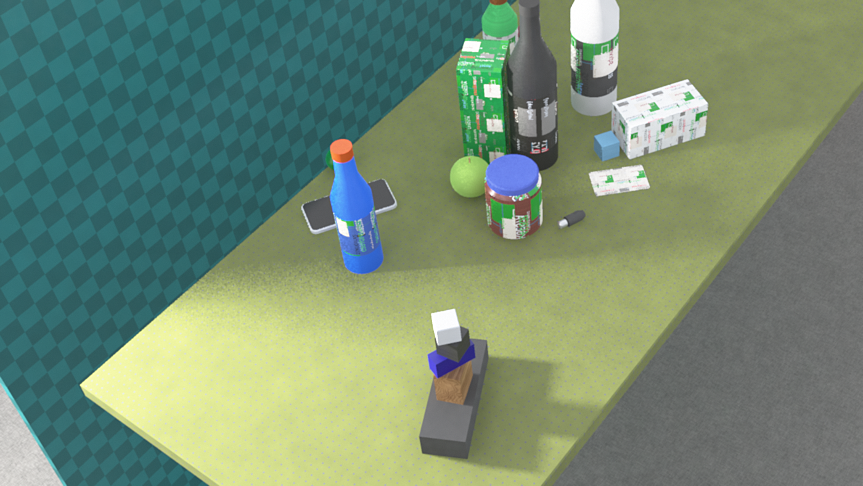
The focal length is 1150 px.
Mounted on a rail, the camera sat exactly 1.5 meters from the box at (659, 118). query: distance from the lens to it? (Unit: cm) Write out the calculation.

Distance from the camera ≈ 150.0 cm (from the question)
No estimate is needed, so the answer is 150.0 cm.
